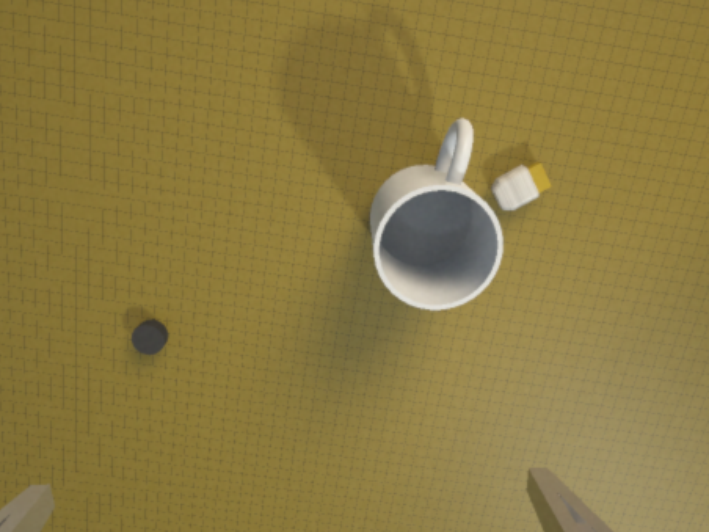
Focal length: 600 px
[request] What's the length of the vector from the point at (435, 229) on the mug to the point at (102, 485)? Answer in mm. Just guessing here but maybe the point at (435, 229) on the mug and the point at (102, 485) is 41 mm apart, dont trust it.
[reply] 364 mm
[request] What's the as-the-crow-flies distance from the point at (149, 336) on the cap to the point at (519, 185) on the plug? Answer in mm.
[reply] 299 mm
